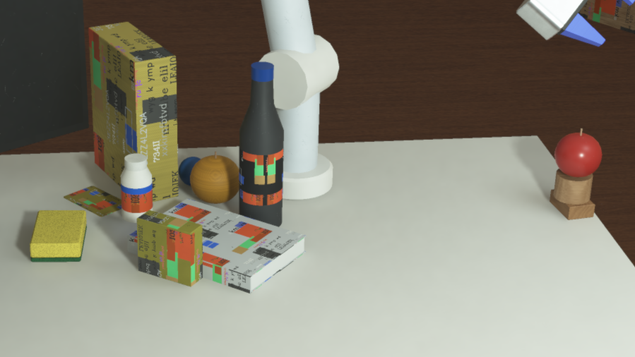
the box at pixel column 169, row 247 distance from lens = 172 cm
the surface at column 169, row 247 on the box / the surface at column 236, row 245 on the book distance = 10 cm
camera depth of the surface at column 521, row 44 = 467 cm
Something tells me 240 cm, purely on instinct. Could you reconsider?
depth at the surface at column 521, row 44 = 467 cm
